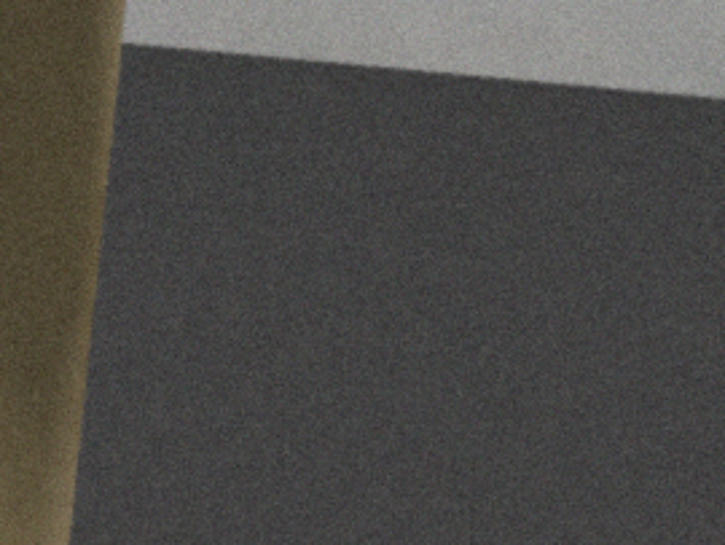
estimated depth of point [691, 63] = 3.08 meters
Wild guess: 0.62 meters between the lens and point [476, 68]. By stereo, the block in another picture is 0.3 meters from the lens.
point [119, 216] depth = 2.78 meters
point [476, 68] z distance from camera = 3.16 meters
